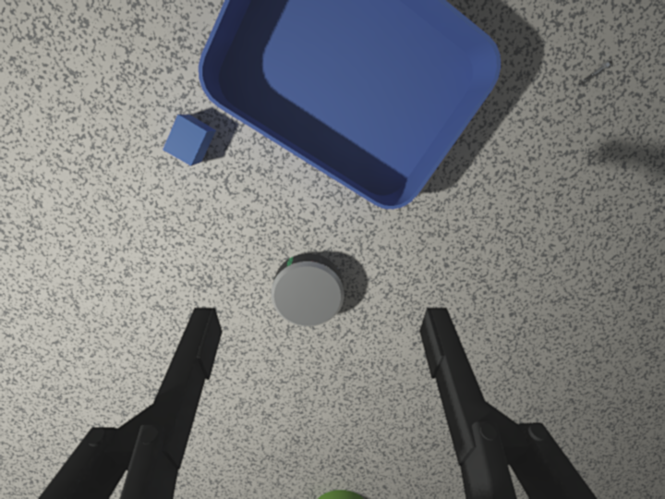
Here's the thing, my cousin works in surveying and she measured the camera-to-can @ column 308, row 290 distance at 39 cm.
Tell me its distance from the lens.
39 cm.
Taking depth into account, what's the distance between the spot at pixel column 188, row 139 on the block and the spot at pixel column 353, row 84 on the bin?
17.2 cm.
